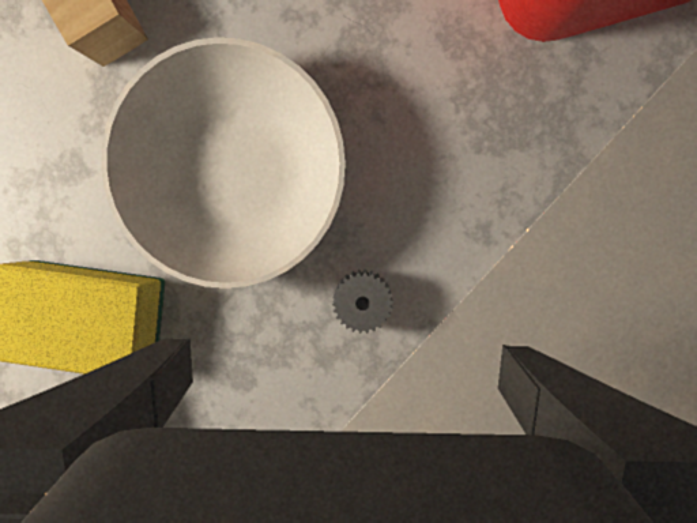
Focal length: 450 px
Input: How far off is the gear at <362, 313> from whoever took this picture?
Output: Approx. 0.257 m.
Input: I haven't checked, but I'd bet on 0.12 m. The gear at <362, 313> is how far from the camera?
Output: Approx. 0.257 m.
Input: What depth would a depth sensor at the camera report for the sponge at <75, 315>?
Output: Approx. 0.255 m.
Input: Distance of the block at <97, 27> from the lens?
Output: Approx. 0.24 m.
